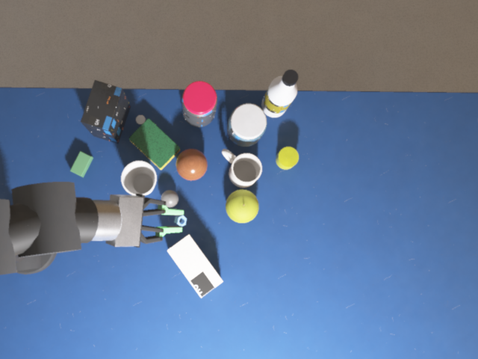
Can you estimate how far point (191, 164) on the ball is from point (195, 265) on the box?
0.22 meters
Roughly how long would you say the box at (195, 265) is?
0.12 meters
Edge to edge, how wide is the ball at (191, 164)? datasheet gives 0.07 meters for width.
0.07 meters
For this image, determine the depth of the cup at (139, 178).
1.37 meters
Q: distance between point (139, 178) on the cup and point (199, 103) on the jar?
0.24 meters
